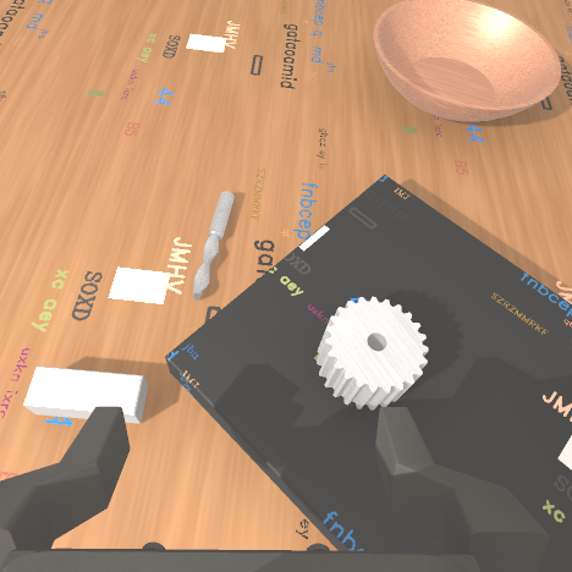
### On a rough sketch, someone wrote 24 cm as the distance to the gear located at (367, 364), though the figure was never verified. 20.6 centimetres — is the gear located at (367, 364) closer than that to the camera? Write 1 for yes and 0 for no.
1

